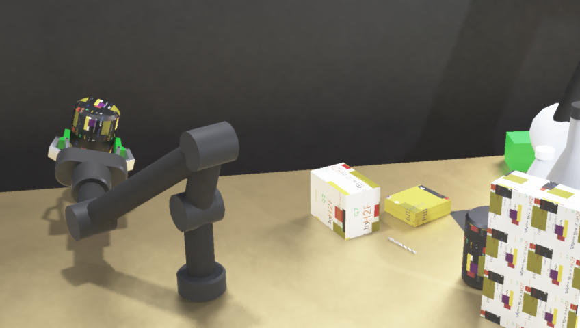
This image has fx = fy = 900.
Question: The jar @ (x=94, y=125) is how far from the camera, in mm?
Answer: Approximately 1575 mm.

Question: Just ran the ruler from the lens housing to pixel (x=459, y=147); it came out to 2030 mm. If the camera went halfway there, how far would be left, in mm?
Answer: That would be 1015 mm.

